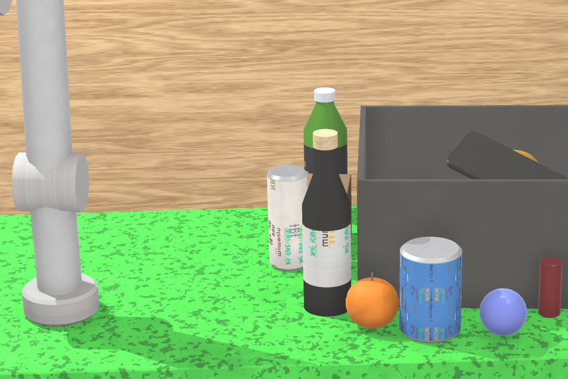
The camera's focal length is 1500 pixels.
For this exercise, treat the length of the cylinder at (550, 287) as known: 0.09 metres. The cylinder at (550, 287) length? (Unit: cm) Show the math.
Actual span ≈ 9.0 cm (as stated)
So the length is 9.0 cm.
